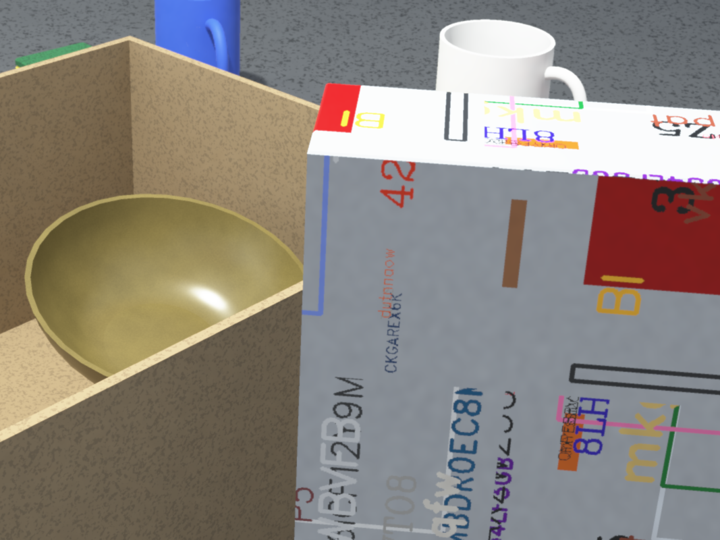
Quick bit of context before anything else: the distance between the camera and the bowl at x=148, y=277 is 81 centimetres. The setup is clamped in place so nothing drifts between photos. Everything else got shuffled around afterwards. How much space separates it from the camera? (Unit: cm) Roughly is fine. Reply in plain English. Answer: It's 81 centimetres away.
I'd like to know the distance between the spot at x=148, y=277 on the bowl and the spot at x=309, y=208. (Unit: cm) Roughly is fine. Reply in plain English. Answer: Straight line: 39 centimetres.
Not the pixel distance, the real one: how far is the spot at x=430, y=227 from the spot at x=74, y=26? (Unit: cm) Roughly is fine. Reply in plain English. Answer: I get 106 centimetres.
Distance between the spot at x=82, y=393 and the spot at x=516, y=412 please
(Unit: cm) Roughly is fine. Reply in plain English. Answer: I get 17 centimetres.
